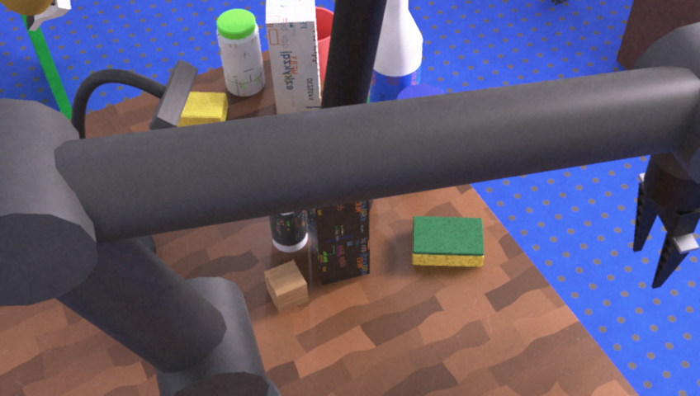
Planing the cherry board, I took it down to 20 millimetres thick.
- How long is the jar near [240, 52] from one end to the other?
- Around 143 millimetres.
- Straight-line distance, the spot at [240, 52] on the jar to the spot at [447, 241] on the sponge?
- Around 448 millimetres.
